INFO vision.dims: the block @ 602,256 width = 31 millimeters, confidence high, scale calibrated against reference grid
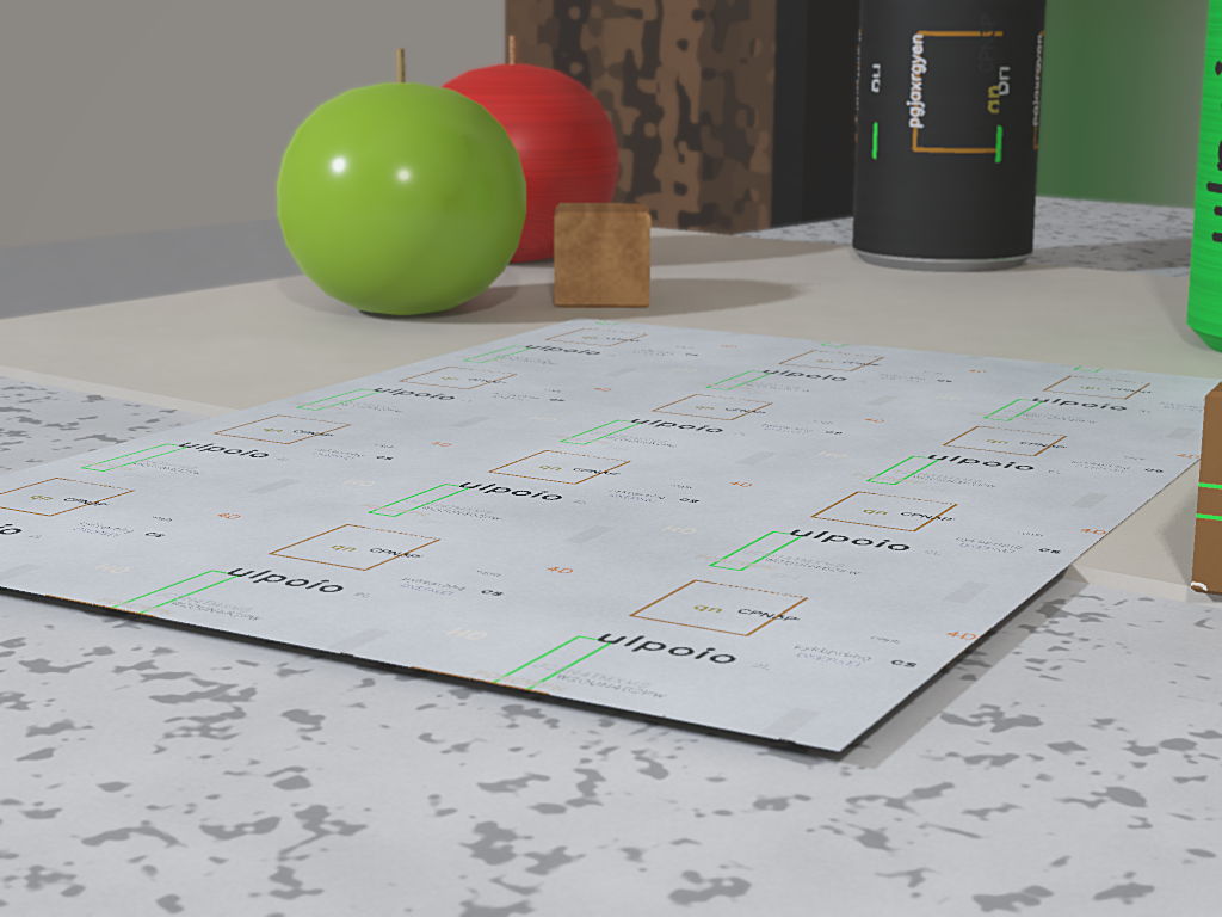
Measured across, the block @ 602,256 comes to 31 millimeters.
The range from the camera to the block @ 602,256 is 668 millimeters.
